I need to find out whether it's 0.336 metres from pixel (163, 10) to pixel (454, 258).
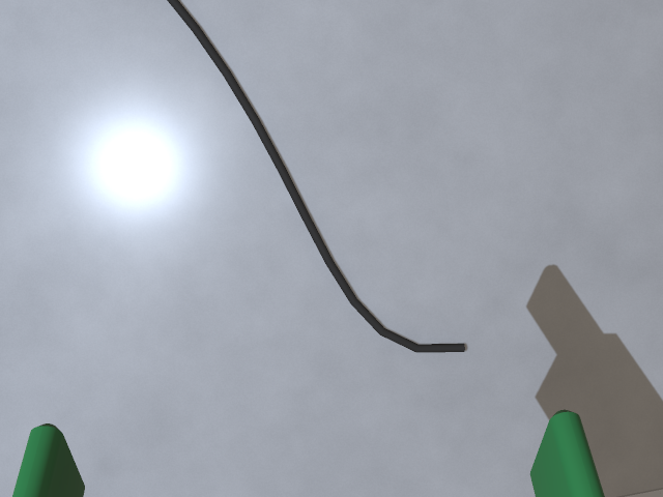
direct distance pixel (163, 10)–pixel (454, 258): 0.19 metres
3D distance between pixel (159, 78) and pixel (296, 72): 0.068 metres
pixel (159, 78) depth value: 0.386 metres
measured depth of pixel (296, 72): 0.385 metres
